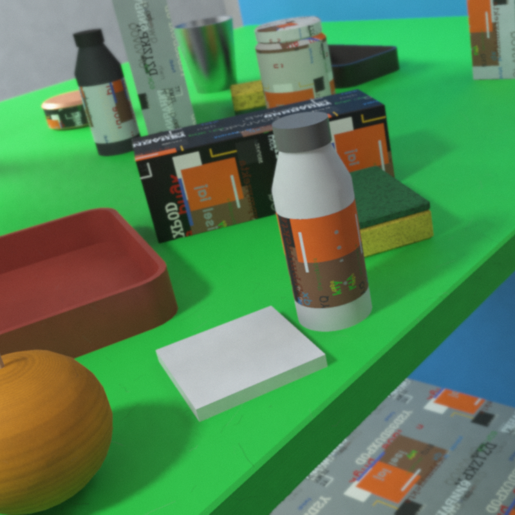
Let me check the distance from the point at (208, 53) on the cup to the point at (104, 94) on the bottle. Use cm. 25.4 cm.
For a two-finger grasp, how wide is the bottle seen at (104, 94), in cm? 4.9 cm.
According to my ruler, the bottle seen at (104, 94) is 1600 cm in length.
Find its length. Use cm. 1600 cm can't be right. It looks like about 13.2 cm.
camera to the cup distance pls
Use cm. 104.4 cm.
